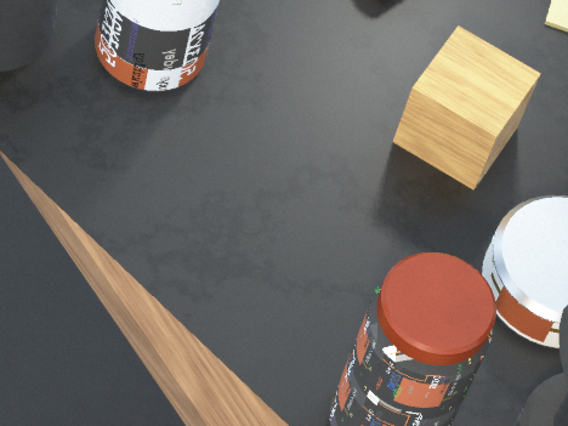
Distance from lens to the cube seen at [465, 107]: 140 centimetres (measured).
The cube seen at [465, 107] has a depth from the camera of 140 centimetres.
